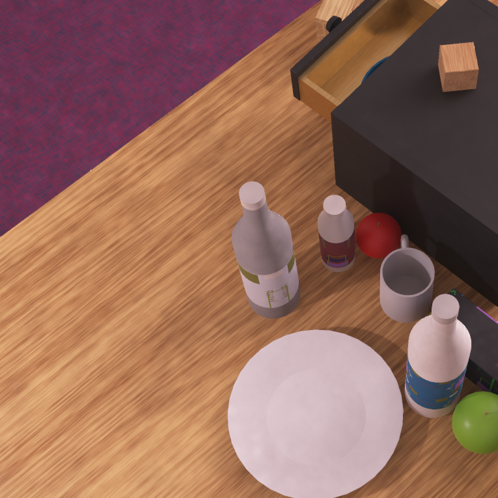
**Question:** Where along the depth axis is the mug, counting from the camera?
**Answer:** 1.49 metres

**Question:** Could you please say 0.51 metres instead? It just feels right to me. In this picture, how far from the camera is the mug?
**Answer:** 1.49 metres

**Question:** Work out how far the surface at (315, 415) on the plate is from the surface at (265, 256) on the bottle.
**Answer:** 0.25 metres

